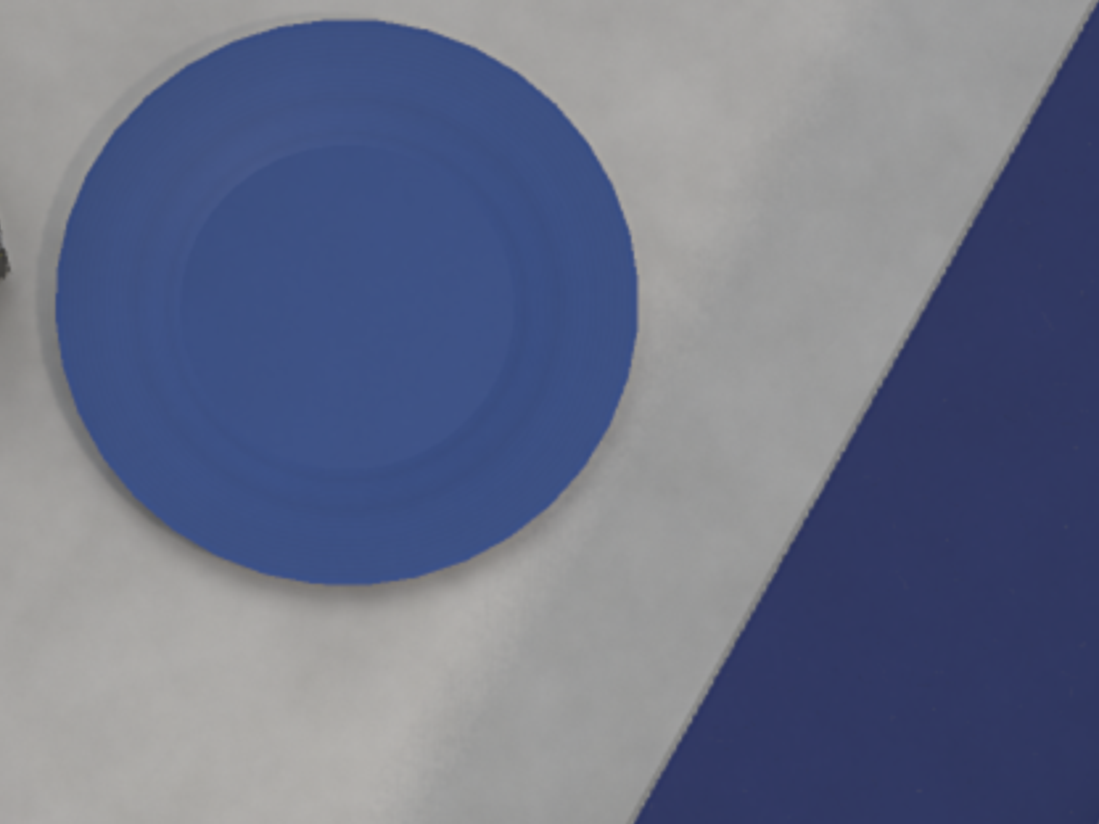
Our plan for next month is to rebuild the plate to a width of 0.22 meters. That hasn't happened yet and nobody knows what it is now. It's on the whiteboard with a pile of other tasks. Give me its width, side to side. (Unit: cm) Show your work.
Distance from the camera ≈ 221.7 cm
Endpoints: (72, 393), (621, 210)
Span in pixels = √((621 - 72)² + (393 - 210)²) = 579 px
Focal length ≈ 5210 px
Actual span = distance from the camera · span in pixels / focal length = 221.7 · 579 / 5210 = 24.6 cm
